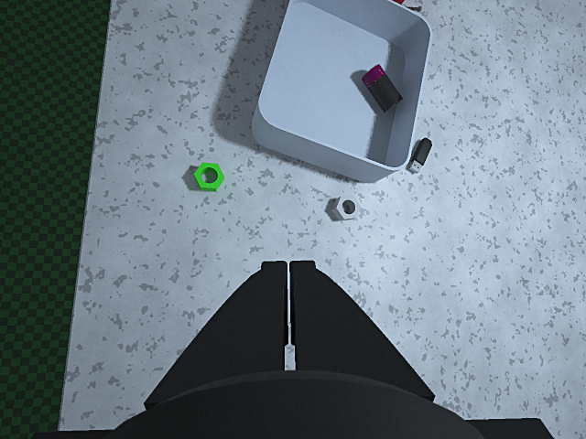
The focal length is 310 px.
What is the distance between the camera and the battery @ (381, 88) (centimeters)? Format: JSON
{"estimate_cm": 36.7}

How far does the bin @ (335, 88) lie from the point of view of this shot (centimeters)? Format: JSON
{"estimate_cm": 37.7}

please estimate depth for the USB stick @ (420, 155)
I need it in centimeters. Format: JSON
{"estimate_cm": 38.6}

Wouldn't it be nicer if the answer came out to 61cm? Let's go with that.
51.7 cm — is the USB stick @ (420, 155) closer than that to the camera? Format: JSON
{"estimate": true}

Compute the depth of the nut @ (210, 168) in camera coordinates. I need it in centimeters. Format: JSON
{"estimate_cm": 31.6}

